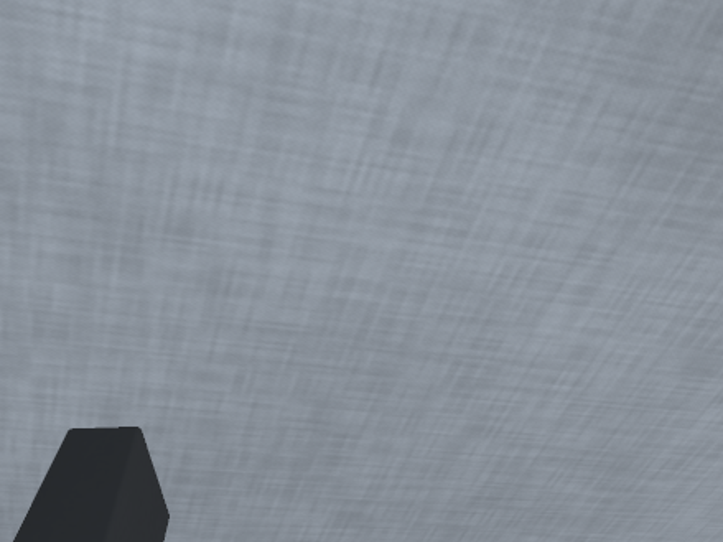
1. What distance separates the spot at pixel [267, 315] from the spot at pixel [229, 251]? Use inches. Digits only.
0.7
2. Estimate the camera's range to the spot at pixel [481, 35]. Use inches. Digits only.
5.6
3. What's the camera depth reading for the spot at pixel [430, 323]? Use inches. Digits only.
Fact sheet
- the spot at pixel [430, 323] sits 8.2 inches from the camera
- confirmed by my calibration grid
8.2
